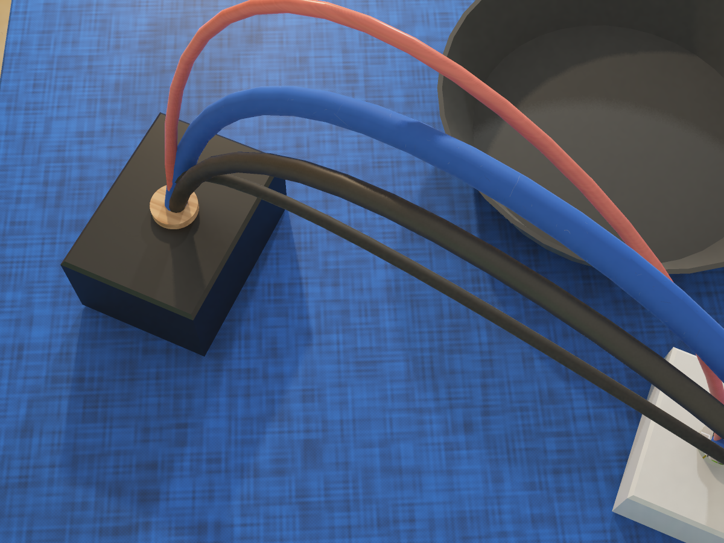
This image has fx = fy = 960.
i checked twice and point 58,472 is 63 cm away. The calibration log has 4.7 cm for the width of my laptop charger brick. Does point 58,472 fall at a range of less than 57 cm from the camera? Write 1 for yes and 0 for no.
0
